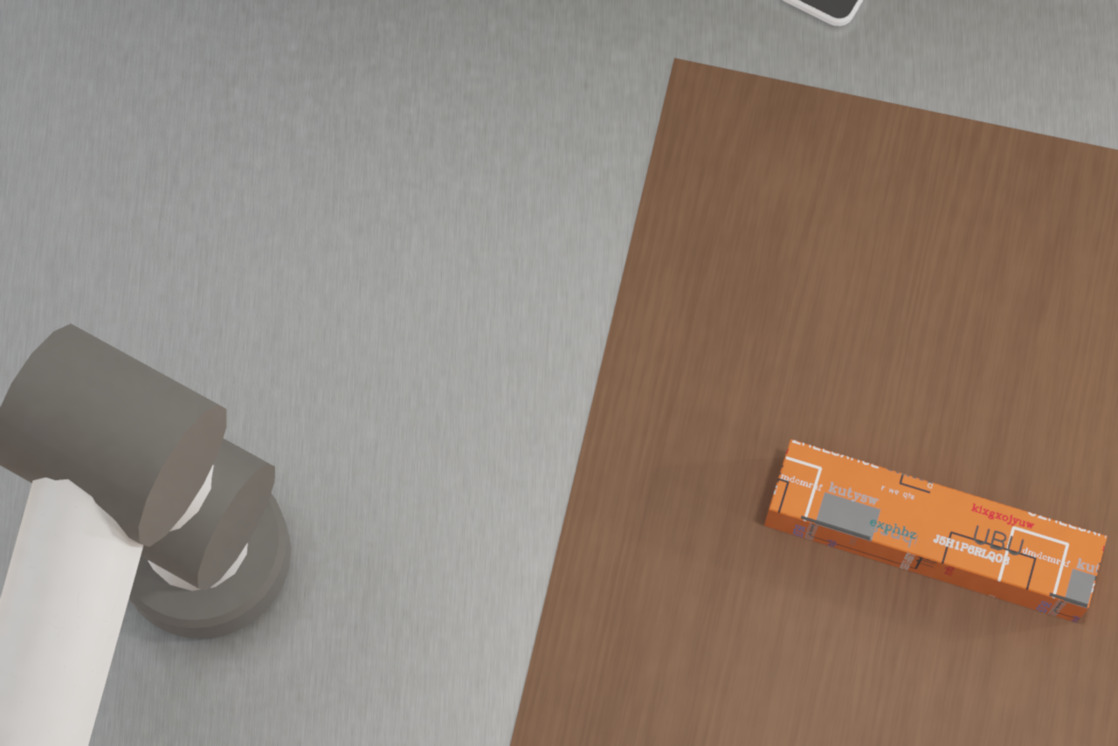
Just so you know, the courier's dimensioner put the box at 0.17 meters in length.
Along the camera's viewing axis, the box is 1.27 meters out.
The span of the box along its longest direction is 0.17 meters.
